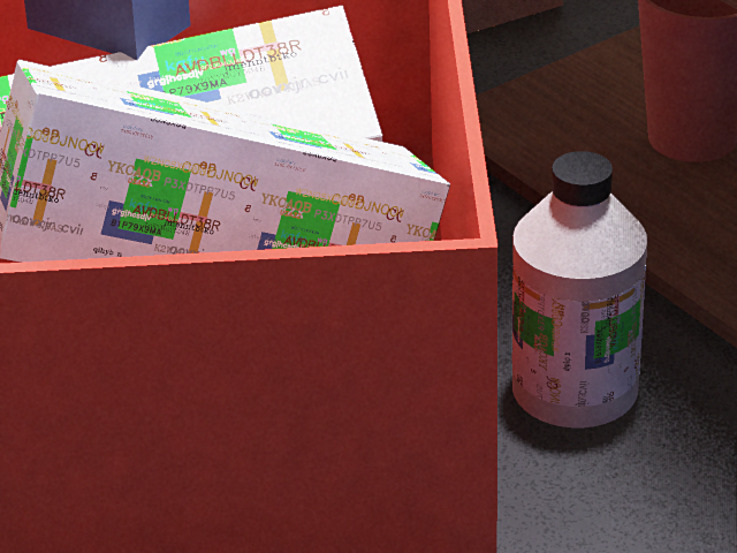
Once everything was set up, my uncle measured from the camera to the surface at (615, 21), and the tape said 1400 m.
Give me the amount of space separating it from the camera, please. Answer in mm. It looks closer to 1385 millimeters, so I'd double-check that 1400 m.
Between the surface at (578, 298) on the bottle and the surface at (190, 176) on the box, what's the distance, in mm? Around 231 millimeters, point to point.
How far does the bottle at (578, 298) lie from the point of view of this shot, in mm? 995 millimeters, roughly.
